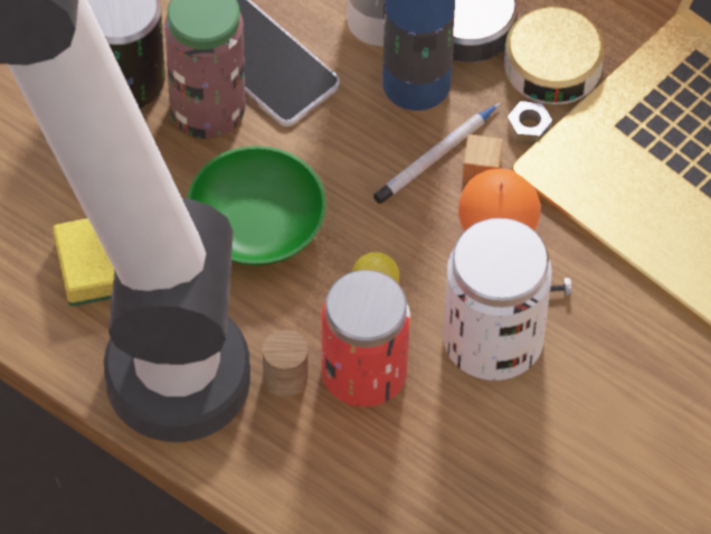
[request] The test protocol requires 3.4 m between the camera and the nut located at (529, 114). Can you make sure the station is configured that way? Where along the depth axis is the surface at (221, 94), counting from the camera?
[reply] 2.8 m.
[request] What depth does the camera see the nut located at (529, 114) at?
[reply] 2.87 m.
